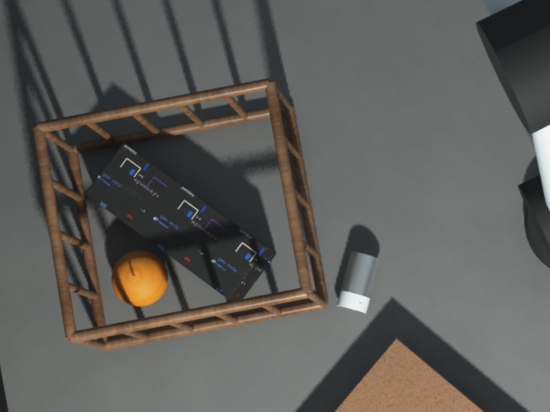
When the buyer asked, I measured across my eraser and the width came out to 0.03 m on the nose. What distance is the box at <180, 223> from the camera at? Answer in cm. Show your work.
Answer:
True span ≈ 20.1 cm
Edge pixels: (104, 167), (256, 279)
Span in the image = sqrt((256 - 104)^2 + (279 - 167)^2) = 189 px
Focal length ≈ 1810 px
Depth = focal length * true span / span in the image = 1810 * 20.1 / 189 = 192.5 cm
